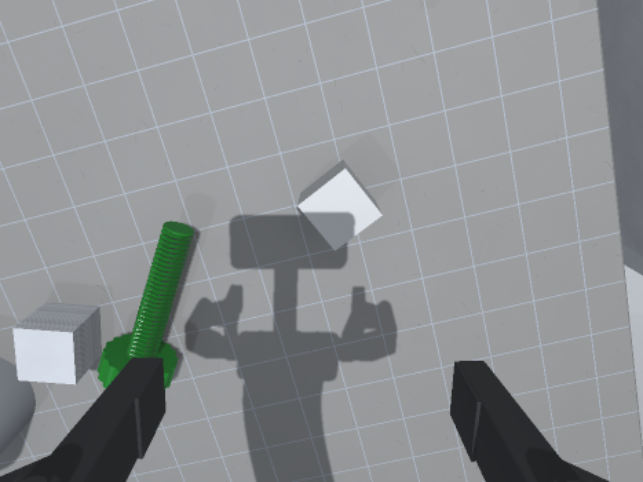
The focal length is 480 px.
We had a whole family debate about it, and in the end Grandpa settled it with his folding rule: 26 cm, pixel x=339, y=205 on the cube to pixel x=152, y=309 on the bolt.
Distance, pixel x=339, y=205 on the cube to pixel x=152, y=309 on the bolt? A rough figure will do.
26 cm
